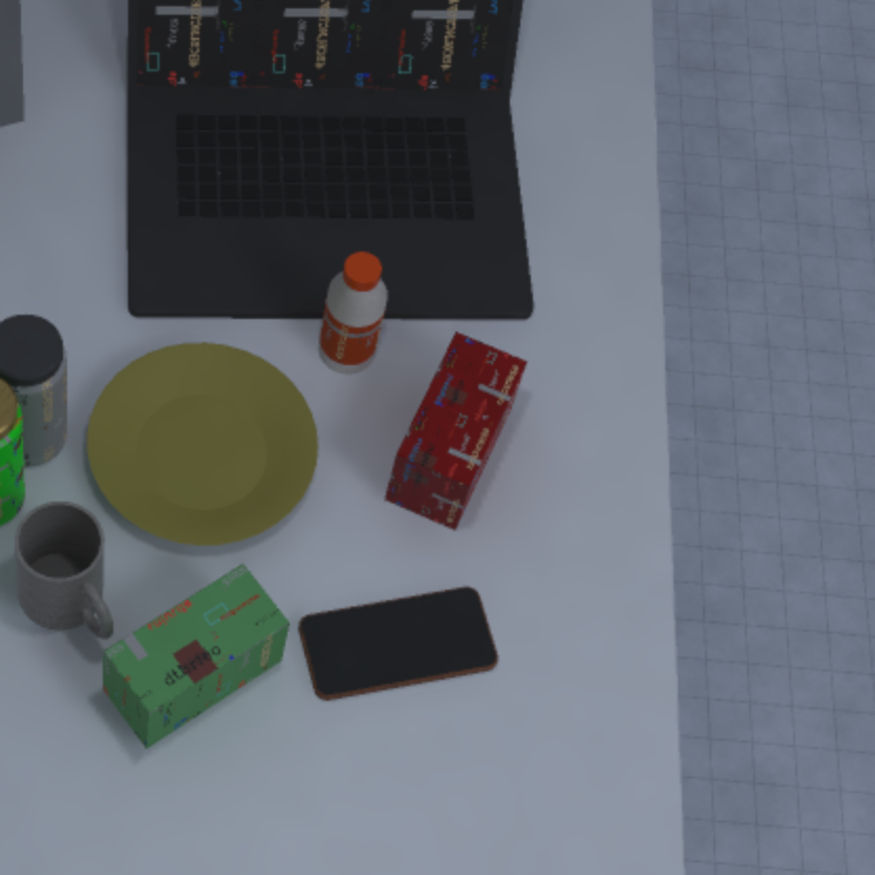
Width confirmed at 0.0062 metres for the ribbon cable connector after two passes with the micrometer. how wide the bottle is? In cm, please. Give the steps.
Depth ≈ 180.2 cm
Opposite edges: (327, 307), (382, 318)
Span in the image = sqrt((382 - 327)^2 + (318 - 307)^2) = 56 px
Focal length ≈ 2200 px
Physical span = depth * span in the image / focal length = 180.2 * 56 / 2200 = 4.6 cm
